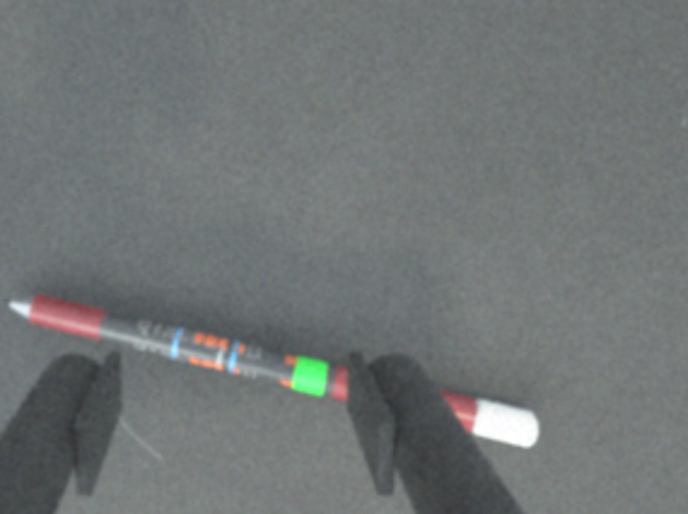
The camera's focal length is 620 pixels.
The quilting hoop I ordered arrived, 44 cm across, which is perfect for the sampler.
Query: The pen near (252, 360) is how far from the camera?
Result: Roughly 15 cm.
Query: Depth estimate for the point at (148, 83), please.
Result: 16.5 cm or so.
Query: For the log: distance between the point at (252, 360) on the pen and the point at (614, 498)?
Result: Close to 8.6 cm.
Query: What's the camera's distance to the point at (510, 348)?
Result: Roughly 16.2 cm.
